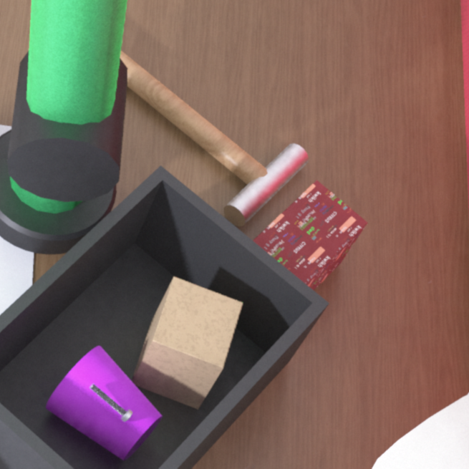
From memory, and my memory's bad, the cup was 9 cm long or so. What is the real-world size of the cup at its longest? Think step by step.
Distance from the camera ≈ 144.5 cm
Edge pixels: (68, 373), (144, 440)
Size in the image = √((144 - 68)² + (440 - 373)²) = 101 px
Focal length ≈ 1640 px
Actual size = distance from the camera × size in the image / focal length = 144.5 × 101 / 1640 = 8.9 cm
